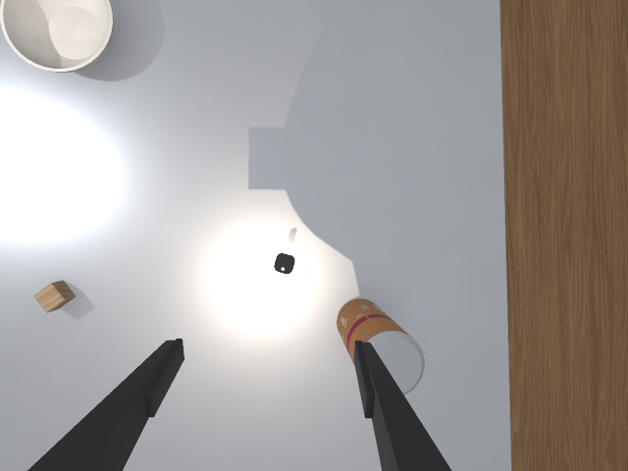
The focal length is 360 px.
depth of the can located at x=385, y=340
Approximately 27.6 cm.
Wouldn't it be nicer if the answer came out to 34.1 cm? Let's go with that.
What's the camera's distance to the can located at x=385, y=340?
Approximately 27.6 cm.
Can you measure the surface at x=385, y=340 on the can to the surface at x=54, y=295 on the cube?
Approximately 33.1 cm.
